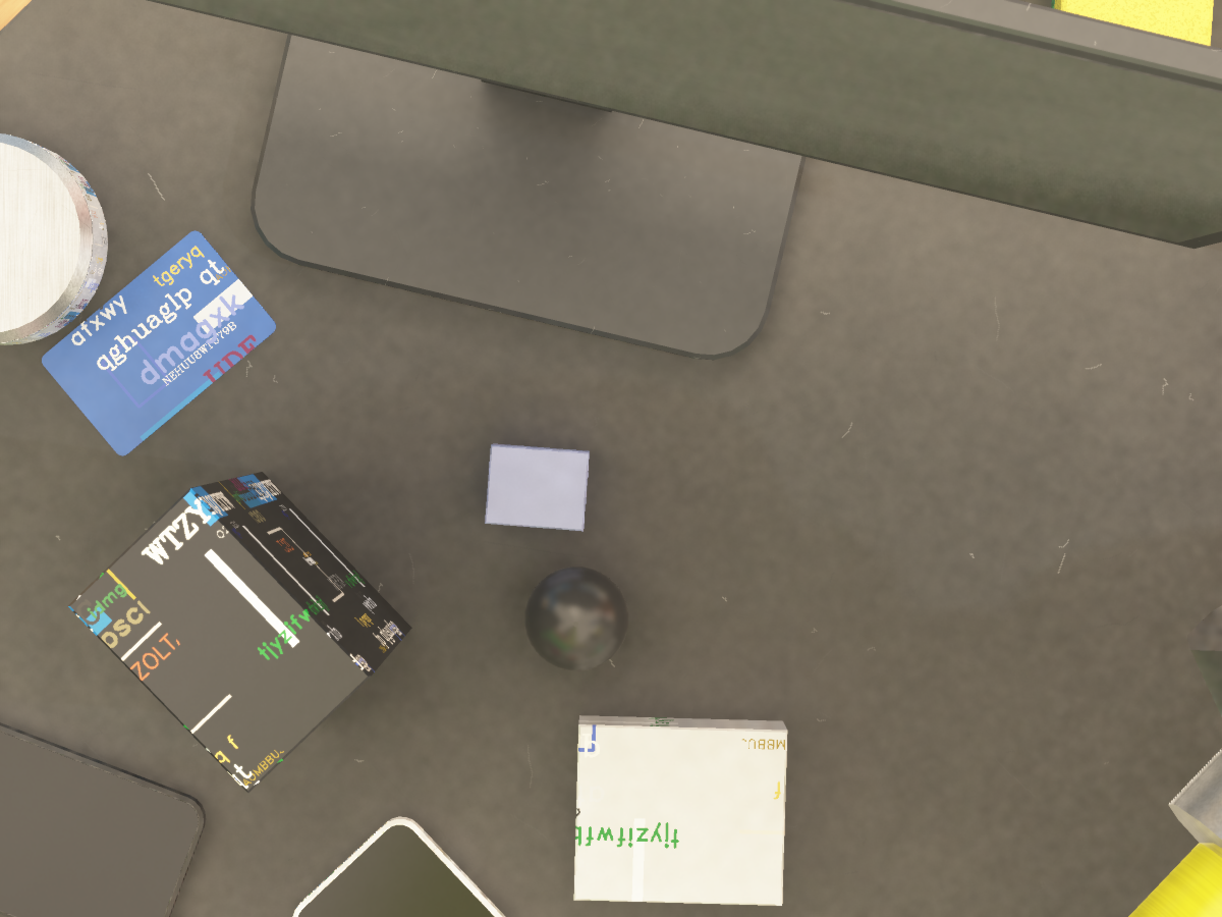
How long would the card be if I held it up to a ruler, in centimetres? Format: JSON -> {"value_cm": 8.6}
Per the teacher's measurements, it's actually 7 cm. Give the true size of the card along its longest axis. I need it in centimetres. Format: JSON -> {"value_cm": 7}
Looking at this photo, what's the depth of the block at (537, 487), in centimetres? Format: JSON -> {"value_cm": 73.3}
